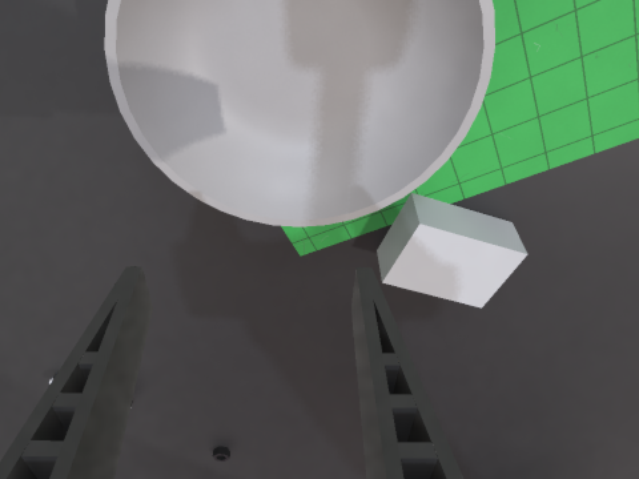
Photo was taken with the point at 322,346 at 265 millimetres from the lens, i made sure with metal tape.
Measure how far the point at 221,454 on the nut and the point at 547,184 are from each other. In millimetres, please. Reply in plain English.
247 millimetres

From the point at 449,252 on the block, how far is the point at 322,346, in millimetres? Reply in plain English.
95 millimetres

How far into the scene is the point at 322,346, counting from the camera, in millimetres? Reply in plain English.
The answer is 265 millimetres.

